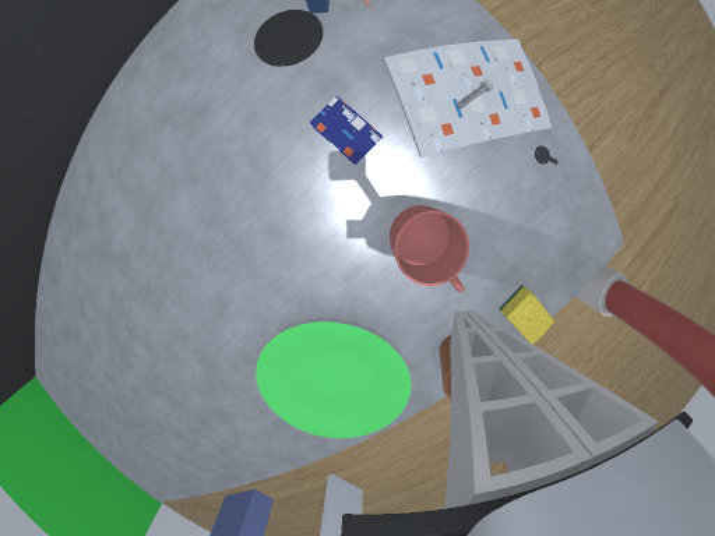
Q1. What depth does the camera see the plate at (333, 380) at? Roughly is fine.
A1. 44 cm

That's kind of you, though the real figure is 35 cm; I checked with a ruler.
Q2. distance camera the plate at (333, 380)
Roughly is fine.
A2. 35 cm

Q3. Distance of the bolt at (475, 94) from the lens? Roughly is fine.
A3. 23 cm

